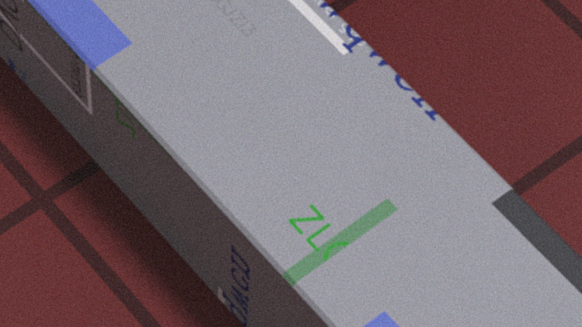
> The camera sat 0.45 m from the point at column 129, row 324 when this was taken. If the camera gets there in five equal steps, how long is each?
0.09 m
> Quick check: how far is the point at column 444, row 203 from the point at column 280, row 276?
0.033 m
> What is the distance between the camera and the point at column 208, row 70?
0.438 m
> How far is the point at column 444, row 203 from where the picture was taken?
0.425 m
